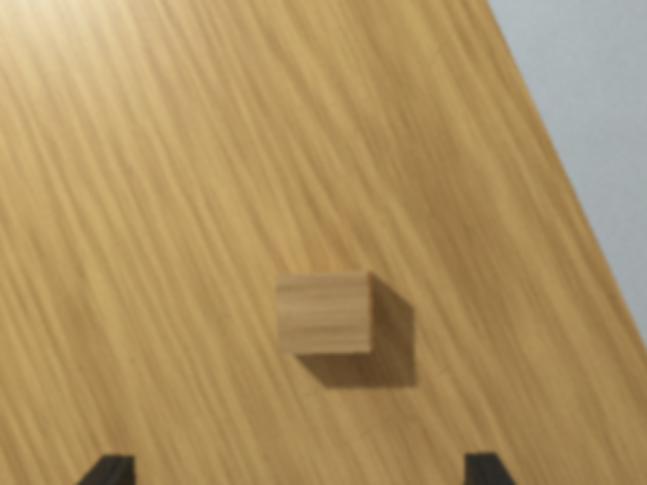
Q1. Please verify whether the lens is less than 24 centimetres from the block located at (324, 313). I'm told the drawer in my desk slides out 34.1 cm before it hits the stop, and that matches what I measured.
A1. no

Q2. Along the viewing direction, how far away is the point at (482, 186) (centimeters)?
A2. 31 centimetres

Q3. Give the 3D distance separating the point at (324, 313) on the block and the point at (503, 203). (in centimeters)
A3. 8.2 centimetres

